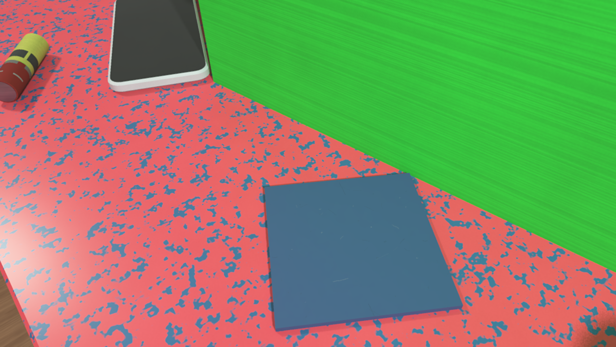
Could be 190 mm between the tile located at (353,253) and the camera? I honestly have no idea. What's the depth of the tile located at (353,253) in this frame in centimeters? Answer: 21.5 cm
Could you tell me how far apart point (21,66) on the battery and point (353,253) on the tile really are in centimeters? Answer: 27.1 cm
